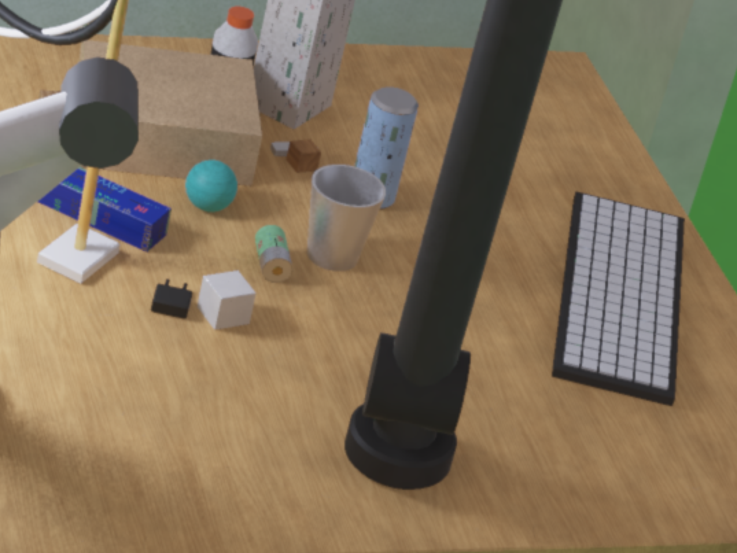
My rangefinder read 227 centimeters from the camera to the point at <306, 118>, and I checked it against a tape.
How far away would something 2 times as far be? Going by the figure you gave, it's 454 centimeters.
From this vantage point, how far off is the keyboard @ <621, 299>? It's 212 centimeters away.
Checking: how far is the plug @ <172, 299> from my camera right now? That's 199 centimeters.
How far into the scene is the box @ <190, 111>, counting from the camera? The depth is 215 centimeters.
